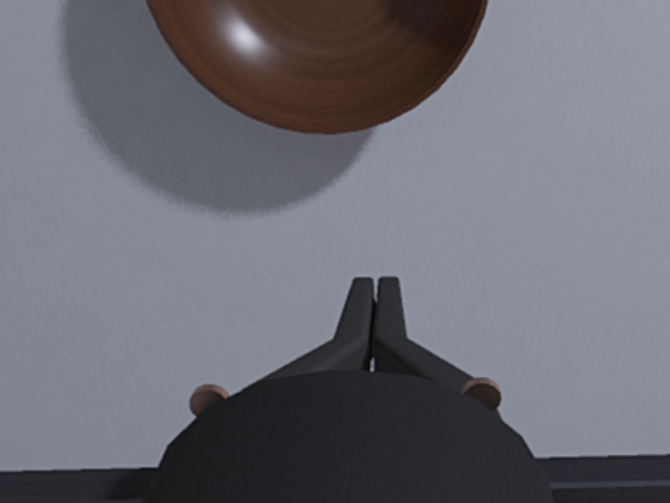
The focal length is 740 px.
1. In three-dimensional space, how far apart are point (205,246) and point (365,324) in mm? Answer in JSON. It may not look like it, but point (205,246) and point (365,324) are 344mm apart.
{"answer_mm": 344}
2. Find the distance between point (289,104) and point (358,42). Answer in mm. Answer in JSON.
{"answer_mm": 52}
